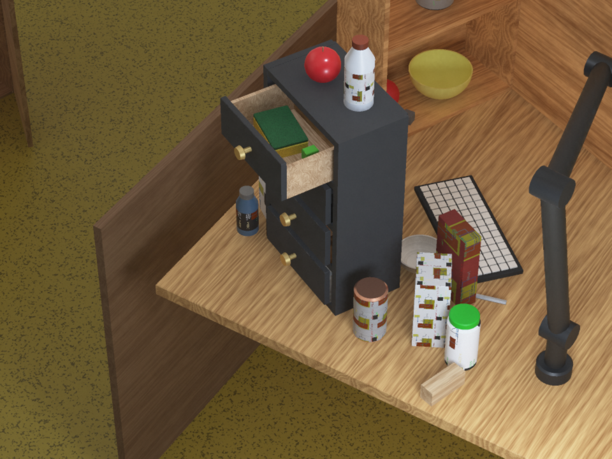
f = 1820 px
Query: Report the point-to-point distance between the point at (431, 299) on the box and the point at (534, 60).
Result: My estimate is 0.8 m.
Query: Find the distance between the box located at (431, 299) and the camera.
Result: The box located at (431, 299) sits about 3.4 m away.
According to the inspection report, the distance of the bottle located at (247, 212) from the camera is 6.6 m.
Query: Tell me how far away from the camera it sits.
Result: That's 6.6 m.
